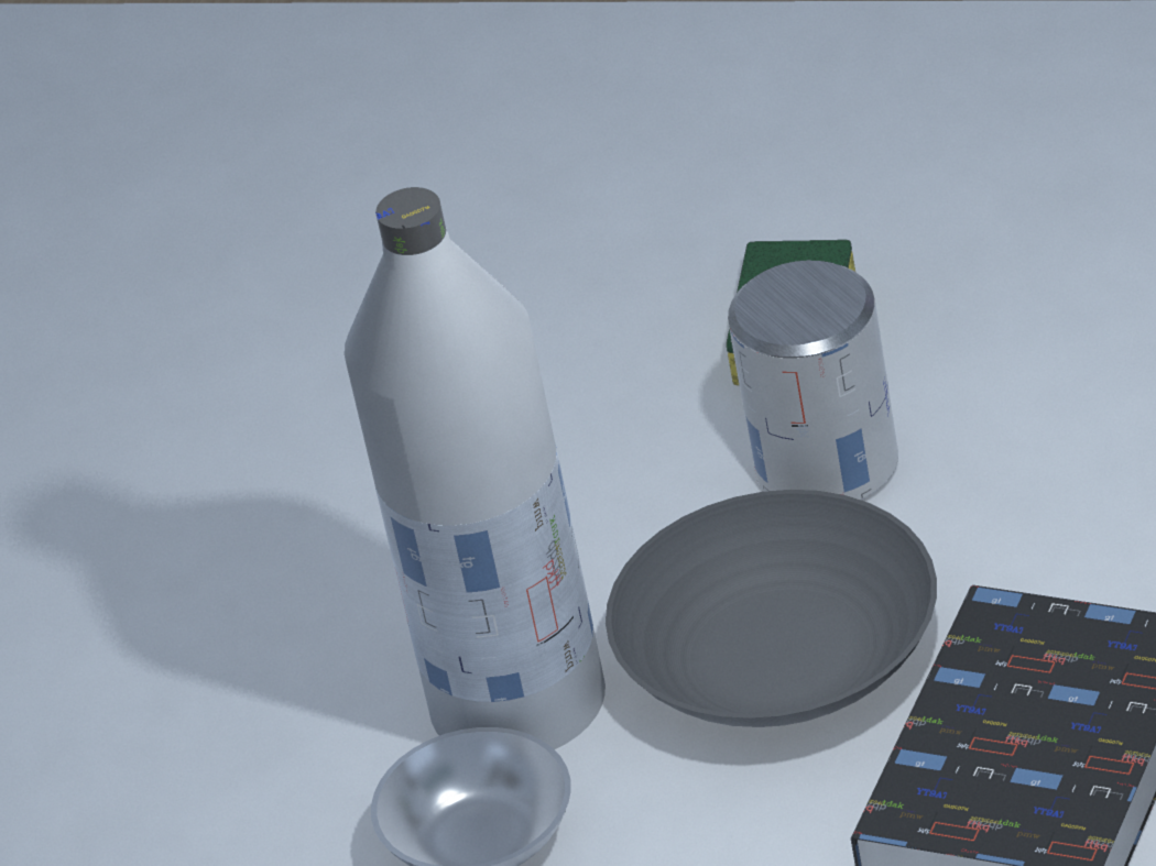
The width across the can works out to 7 centimetres.
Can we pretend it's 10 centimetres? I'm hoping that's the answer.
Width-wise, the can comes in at 7 centimetres.
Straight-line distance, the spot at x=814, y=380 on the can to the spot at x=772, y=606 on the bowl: 11 centimetres.
